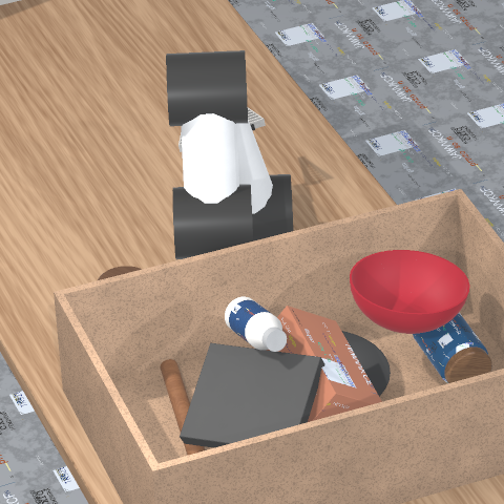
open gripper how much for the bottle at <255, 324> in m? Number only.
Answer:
0.05
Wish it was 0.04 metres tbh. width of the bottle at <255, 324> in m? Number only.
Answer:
0.05
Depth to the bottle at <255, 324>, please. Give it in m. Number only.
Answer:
3.68
